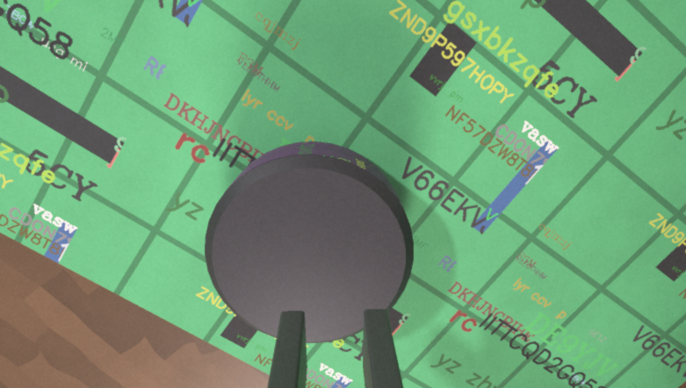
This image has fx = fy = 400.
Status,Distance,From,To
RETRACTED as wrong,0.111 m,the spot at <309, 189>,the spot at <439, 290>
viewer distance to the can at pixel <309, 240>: 0.155 m.
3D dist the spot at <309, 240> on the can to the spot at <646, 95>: 0.161 m.
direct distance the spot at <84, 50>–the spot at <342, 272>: 0.14 m.
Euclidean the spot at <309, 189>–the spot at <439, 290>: 0.098 m.
